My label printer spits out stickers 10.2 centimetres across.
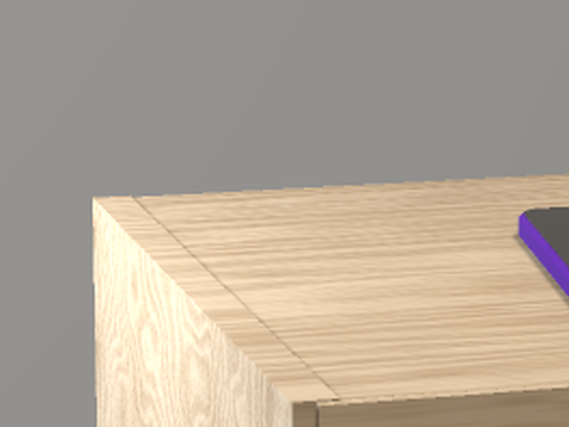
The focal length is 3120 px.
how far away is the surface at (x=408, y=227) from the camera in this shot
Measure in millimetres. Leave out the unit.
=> 1020
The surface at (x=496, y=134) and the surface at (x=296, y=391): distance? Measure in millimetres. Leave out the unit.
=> 2900
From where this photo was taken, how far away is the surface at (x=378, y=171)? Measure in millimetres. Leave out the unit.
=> 3665
